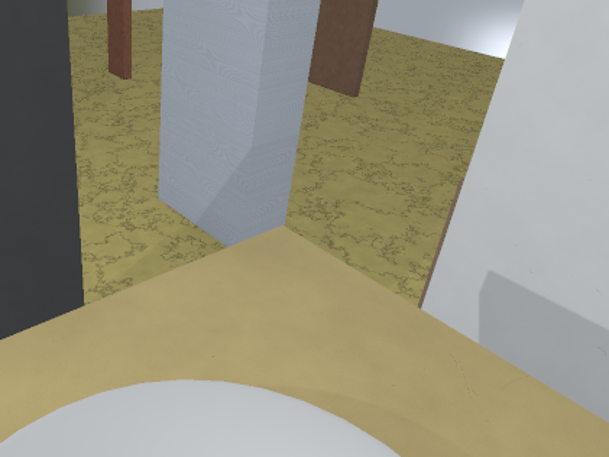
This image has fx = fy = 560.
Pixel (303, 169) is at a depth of 243.2 cm.
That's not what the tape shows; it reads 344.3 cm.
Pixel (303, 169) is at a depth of 344.3 cm.
